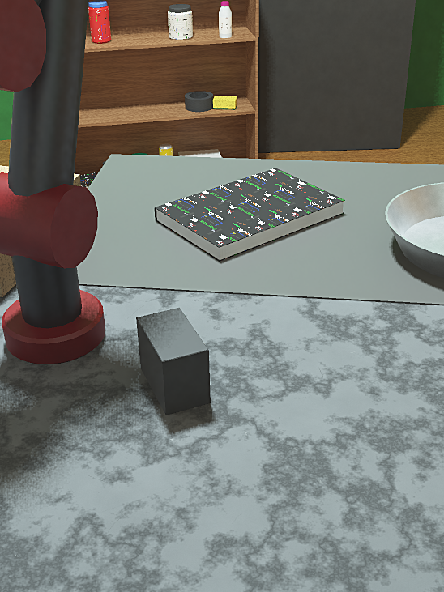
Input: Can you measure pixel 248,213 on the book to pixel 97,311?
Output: Estimated: 322 mm.
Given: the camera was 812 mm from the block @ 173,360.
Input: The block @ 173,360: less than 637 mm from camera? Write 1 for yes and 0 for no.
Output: 0
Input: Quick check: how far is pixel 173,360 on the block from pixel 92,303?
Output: 202 mm
